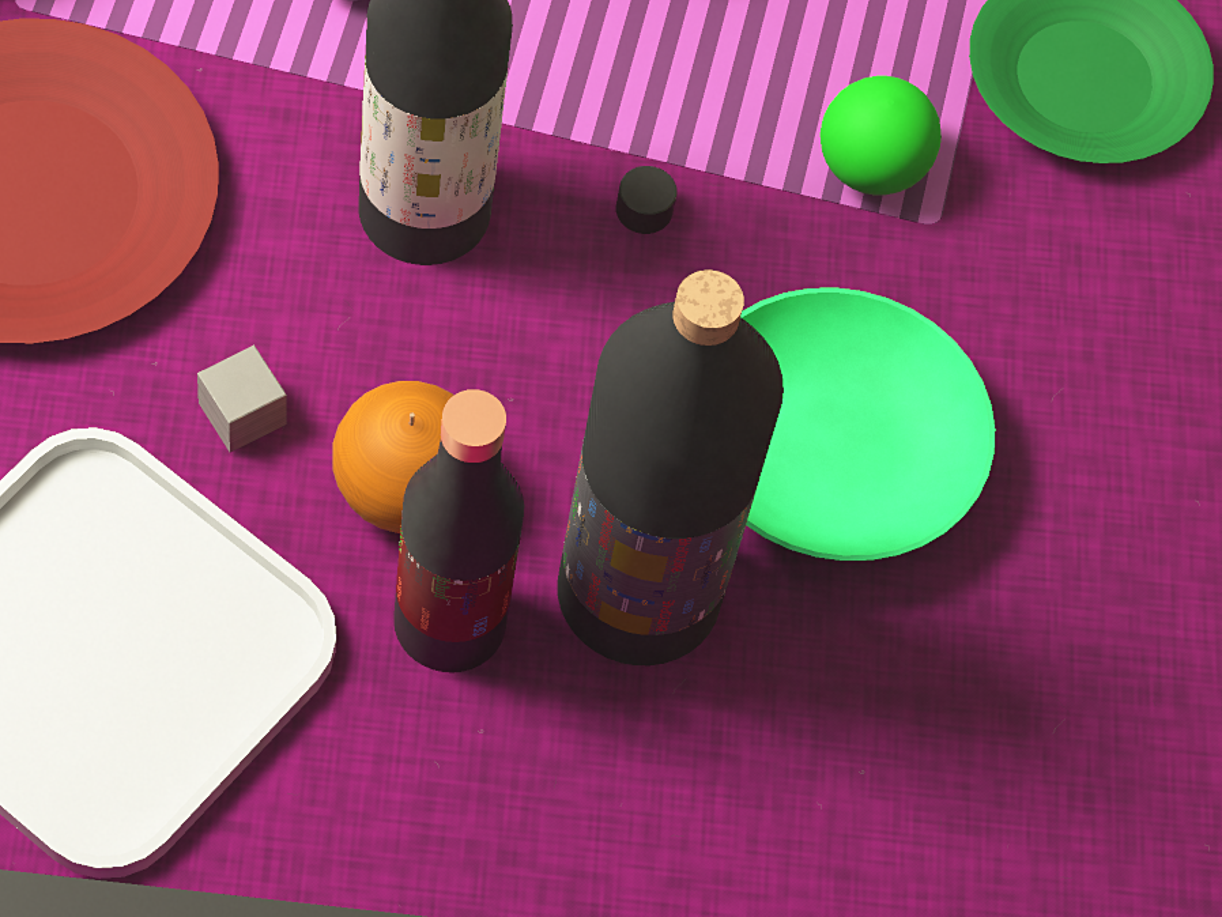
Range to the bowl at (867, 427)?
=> approximately 172 cm
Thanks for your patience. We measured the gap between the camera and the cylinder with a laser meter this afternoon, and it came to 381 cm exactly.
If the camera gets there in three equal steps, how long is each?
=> 127 cm
